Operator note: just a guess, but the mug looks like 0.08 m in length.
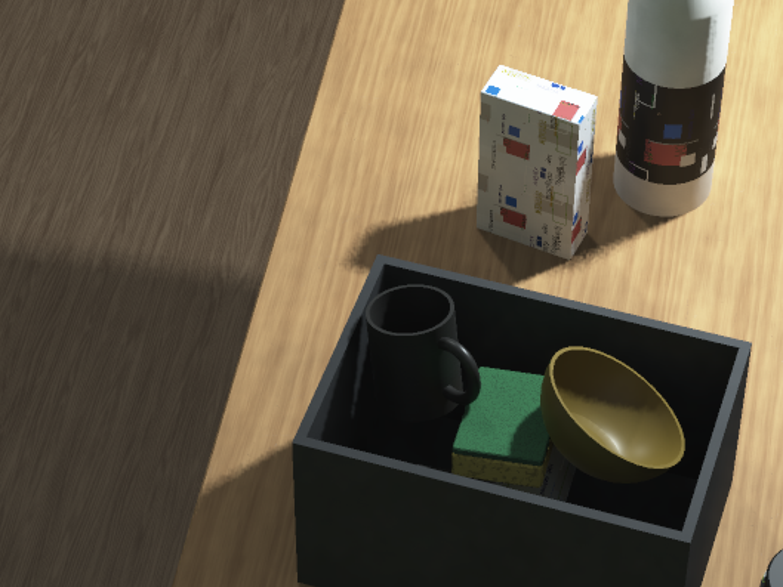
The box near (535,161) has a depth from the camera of 2.28 m.
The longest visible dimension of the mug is 0.1 m.
